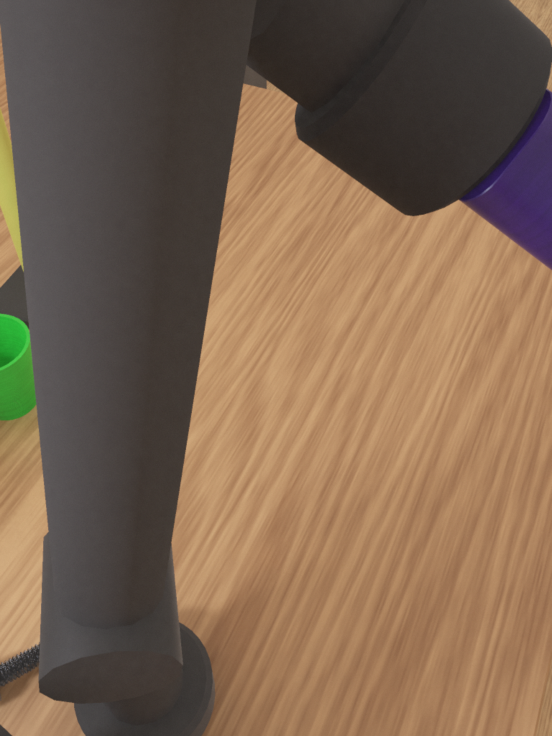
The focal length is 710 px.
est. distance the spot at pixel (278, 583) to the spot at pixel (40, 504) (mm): 210
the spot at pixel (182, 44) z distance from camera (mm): 138
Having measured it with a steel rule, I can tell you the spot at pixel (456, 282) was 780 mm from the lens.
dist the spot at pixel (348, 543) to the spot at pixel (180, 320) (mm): 415
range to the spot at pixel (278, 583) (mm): 553
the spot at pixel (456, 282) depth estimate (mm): 780
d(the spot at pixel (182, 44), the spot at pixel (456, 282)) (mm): 678
